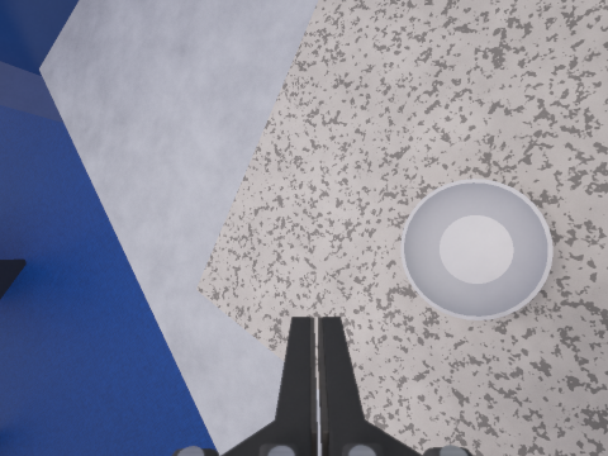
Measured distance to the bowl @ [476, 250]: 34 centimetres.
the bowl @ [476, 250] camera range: 34 centimetres.
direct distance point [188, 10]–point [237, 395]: 50.7 centimetres.
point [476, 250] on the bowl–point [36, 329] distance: 240.5 centimetres.
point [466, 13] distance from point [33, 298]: 244.7 centimetres.
